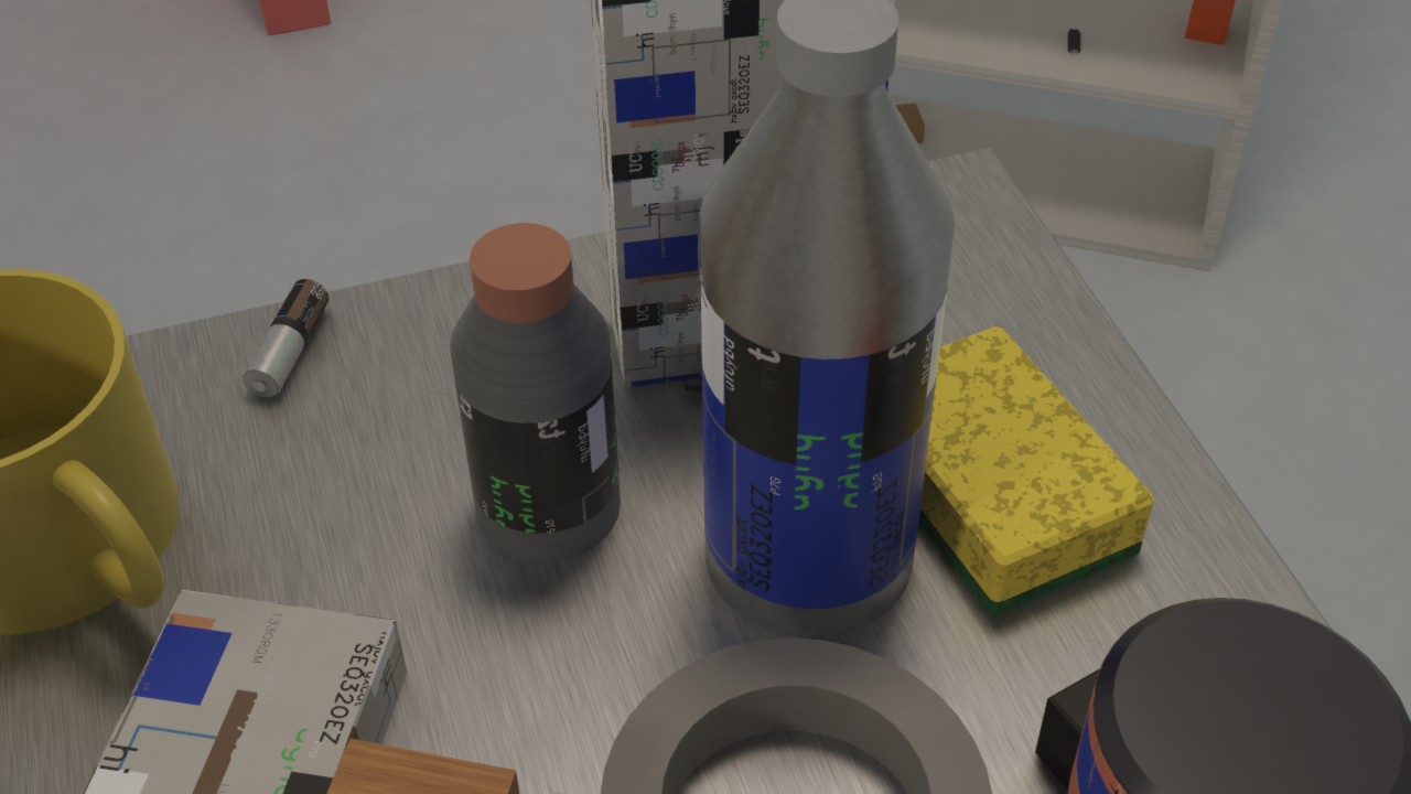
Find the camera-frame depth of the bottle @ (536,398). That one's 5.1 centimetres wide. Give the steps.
Physical span ≈ 5.1 cm (as stated)
Edge pixels: (458, 399), (612, 385)
Span in pixels = √((612 − 458)² + (399 − 385)²) = 155 px
Focal length ≈ 1750 px
Depth = focal length × physical span ÷ span in pixels = 1750 × 5.1 ÷ 155 = 57.6 cm
